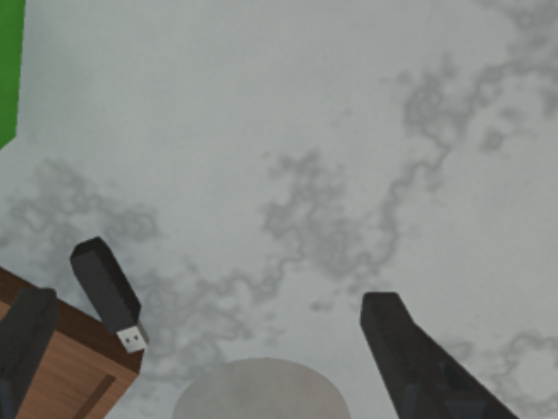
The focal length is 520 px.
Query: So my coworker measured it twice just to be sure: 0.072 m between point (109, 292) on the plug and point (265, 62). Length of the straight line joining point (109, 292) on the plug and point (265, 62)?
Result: According to the information above, 0.072 m.
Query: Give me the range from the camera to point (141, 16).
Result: The depth is 0.113 m.
